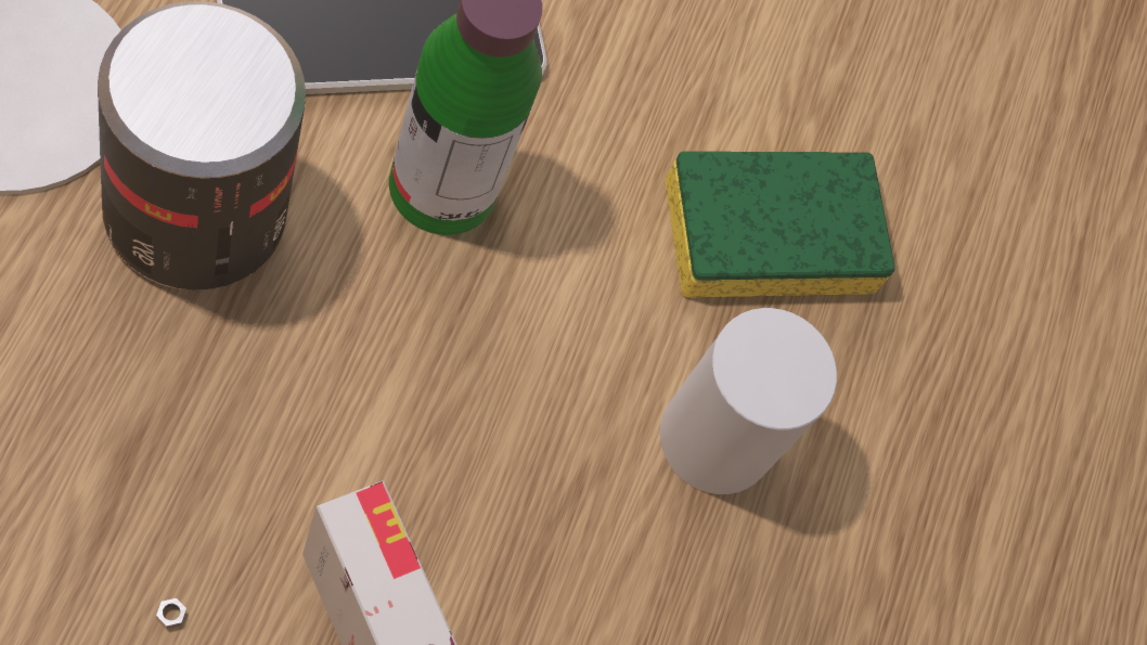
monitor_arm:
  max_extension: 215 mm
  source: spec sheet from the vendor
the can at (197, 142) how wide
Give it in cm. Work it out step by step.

Distance from the camera ≈ 67.8 cm
Opposite edges: (100, 145), (297, 145)
Apparent size = 297 - 100 = 197 px
Focal length ≈ 1840 px
Physical size = distance from the camera × apparent size / focal length = 67.8 × 197 / 1840 = 7.3 cm
